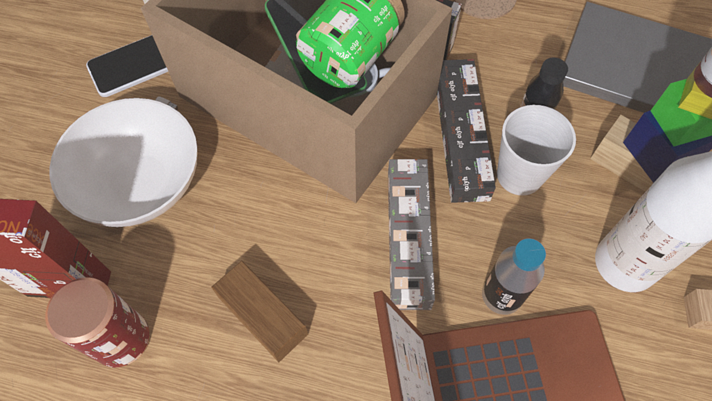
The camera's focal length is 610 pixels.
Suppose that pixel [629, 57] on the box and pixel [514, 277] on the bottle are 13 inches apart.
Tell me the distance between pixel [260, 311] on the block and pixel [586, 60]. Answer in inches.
17.2 inches.
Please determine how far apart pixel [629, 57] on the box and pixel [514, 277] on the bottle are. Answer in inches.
13 inches.
